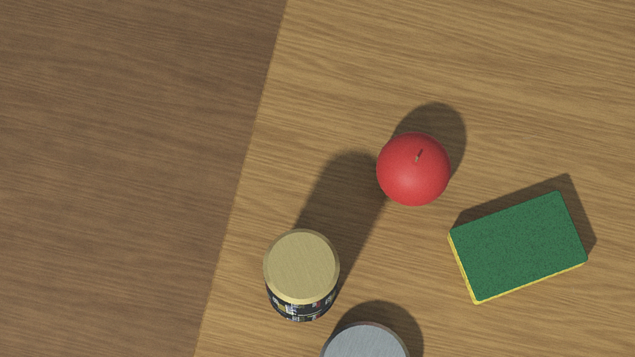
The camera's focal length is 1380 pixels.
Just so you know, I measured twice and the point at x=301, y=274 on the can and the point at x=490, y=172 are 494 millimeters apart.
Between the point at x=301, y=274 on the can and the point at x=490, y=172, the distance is 494 millimeters.
